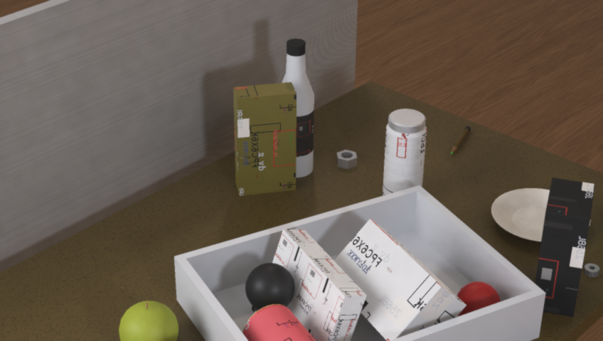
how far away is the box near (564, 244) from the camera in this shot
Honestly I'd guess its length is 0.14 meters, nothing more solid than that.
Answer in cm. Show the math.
Real size ≈ 18.5 cm
Edge pixels: (551, 312), (573, 181)
Size in the image = √((573 - 551)² + (312 - 181)²) = 133 px
Focal length ≈ 1120 px
Distance = focal length · real size / size in the image = 1120 · 18.5 / 133 = 155.8 cm
